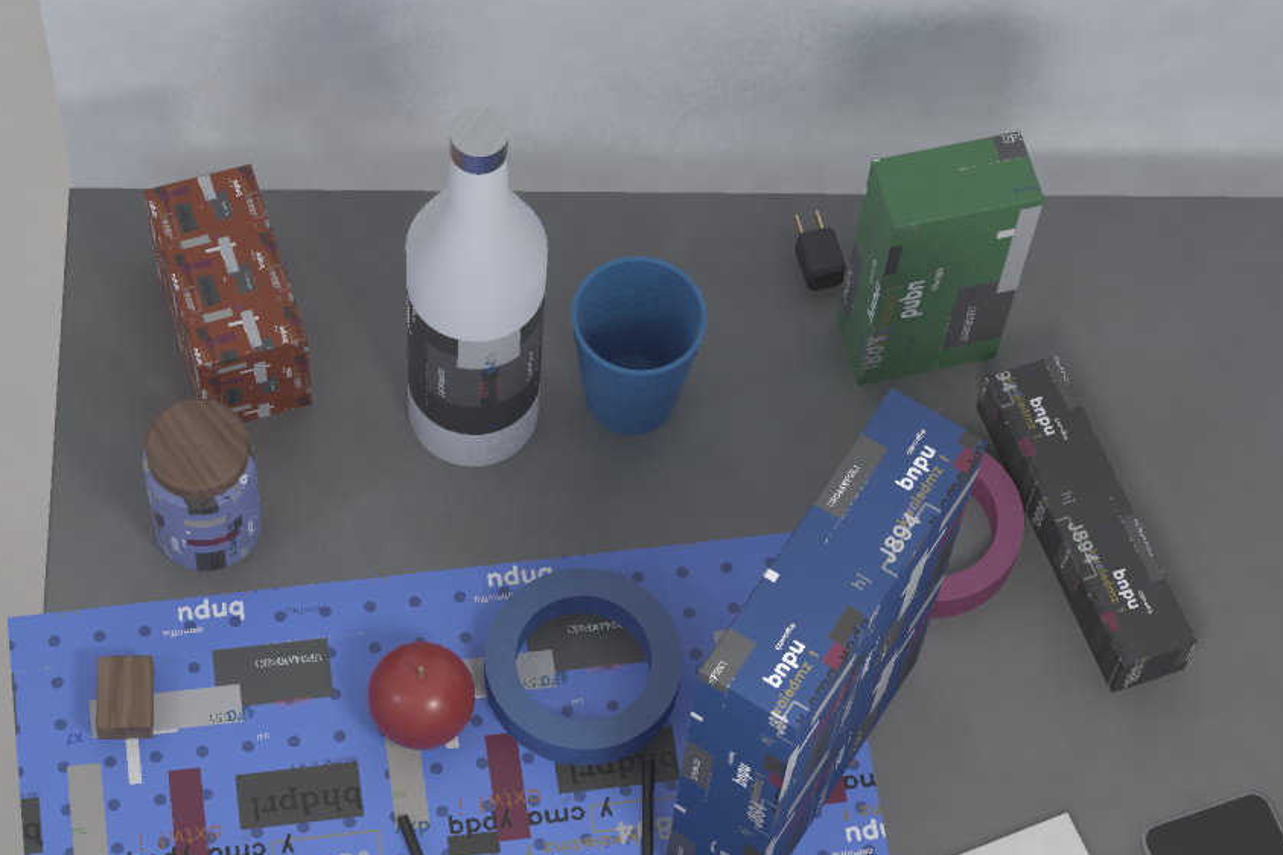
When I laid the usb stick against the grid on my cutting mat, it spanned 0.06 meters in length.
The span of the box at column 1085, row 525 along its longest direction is 0.2 meters.
